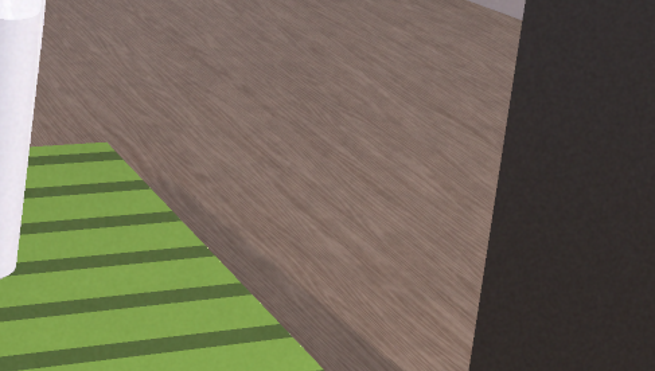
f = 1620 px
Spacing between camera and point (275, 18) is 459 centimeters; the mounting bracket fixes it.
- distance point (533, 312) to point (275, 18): 292 centimeters
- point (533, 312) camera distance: 176 centimeters
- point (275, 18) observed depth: 459 centimeters
